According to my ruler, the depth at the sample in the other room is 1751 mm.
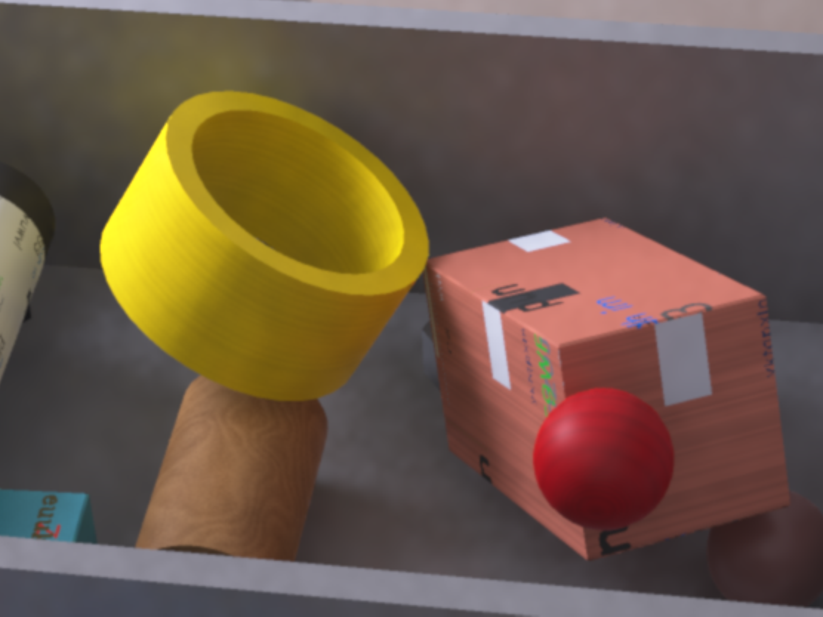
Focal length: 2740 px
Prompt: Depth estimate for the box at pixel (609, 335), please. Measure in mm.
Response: 788

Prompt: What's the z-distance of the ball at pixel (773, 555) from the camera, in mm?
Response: 829

